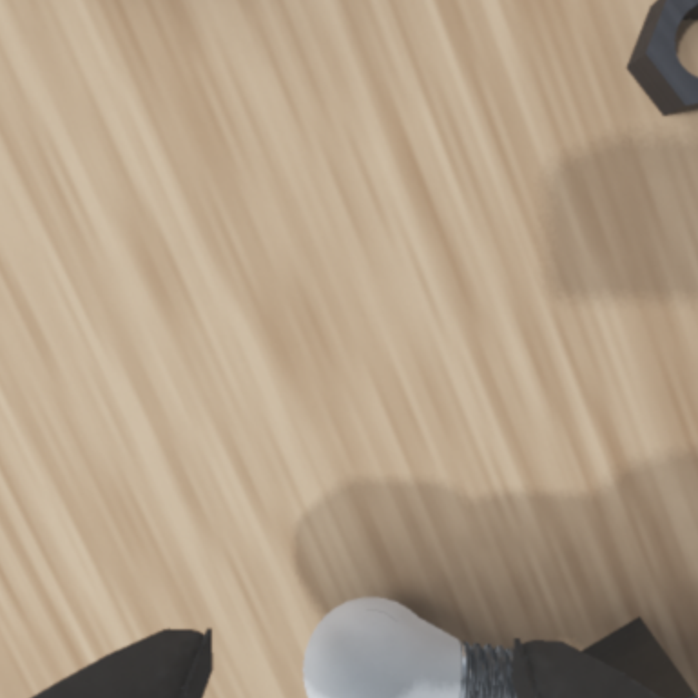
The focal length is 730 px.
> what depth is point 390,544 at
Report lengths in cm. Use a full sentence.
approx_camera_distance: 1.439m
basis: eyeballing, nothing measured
Relative to the camera, point 390,544 sits at a depth of 14.7 centimetres.
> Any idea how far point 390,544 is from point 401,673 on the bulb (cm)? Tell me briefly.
Straight-line distance, point 401,673 on the bulb to point 390,544: 2.7 centimetres.
